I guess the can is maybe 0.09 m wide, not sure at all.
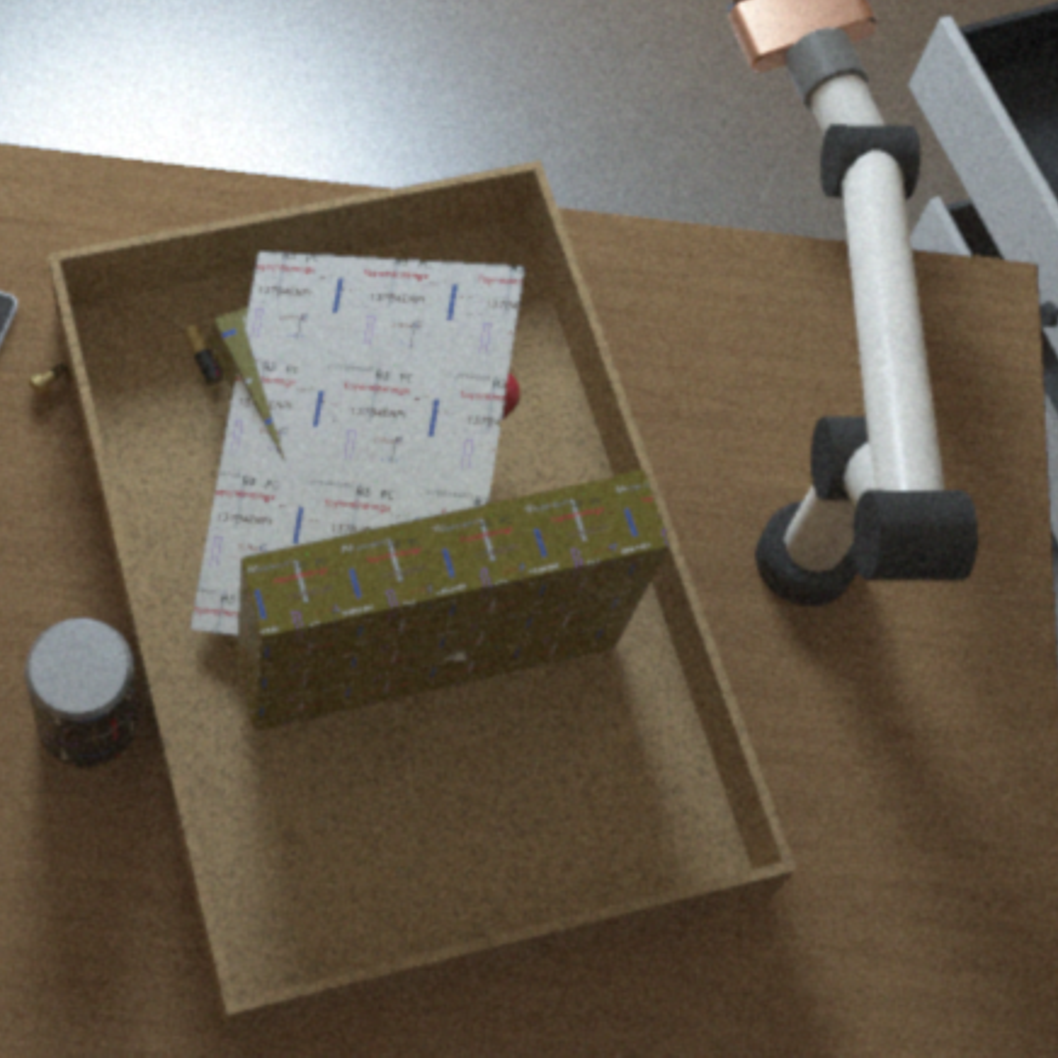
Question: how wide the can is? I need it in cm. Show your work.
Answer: Depth ≈ 143.8 cm
Endpoints: (30, 699), (133, 687)
Size in pixels = √((133 - 30)² + (699 - 687)²) = 104 px
Focal length ≈ 2110 px
Actual size = depth × size in pixels / focal length = 143.8 × 104 / 2110 = 7.1 cm
